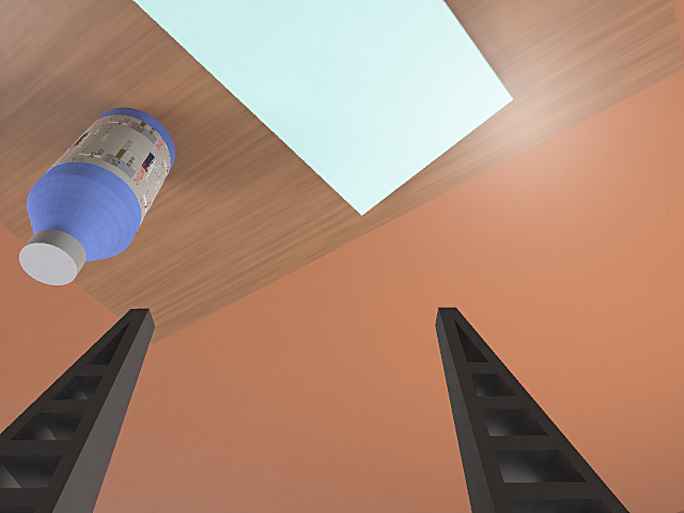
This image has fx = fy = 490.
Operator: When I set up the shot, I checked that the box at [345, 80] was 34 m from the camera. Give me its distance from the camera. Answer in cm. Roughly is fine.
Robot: It looks closer to 34 cm, so I'd double-check that 34 m.
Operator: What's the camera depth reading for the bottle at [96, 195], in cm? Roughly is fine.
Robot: roughly 29 cm
